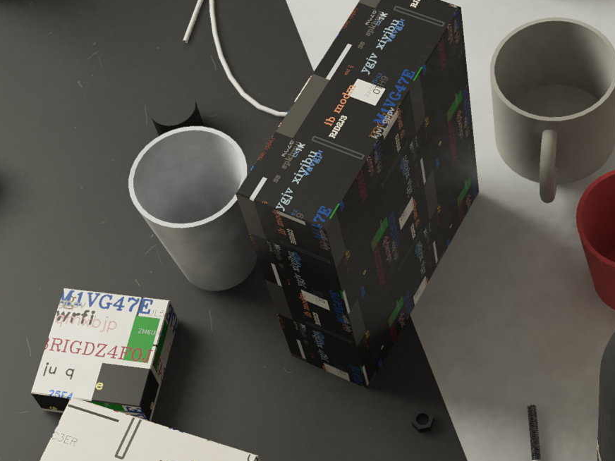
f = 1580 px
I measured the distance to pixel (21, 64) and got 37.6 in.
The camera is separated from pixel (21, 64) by 37.6 in.
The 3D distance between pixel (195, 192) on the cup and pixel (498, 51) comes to 7 in.
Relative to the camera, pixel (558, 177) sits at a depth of 33.5 in.
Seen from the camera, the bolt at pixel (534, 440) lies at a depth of 30.7 in.
